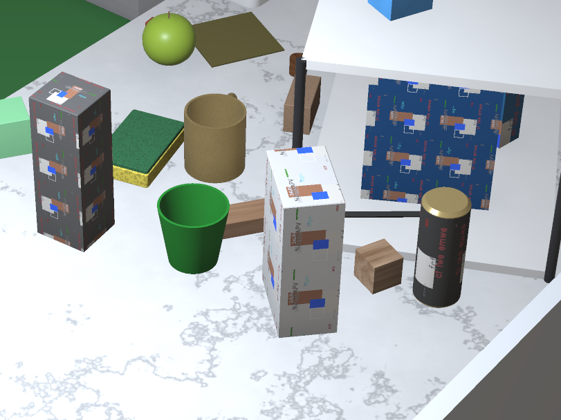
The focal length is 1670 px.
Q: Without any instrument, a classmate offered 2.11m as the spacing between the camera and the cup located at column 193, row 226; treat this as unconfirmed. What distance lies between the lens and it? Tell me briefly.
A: About 1.93m from the camera.
